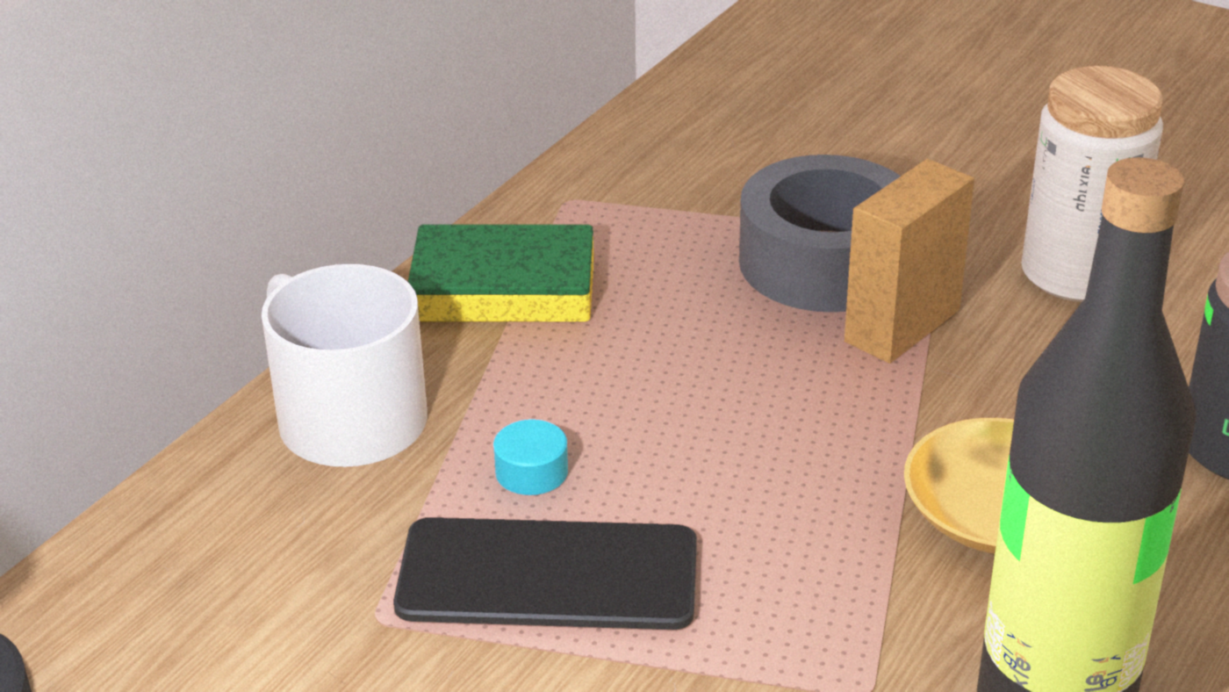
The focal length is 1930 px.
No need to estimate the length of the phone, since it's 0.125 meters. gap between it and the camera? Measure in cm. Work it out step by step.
Physical size ≈ 12.5 cm (from the question)
Edge pixels: (400, 568), (694, 577)
Apparent size = √((694 - 400)² + (577 - 568)²) = 294 px
Depth = focal length · physical size / apparent size = 1930 · 12.5 / 294 = 82.1 cm
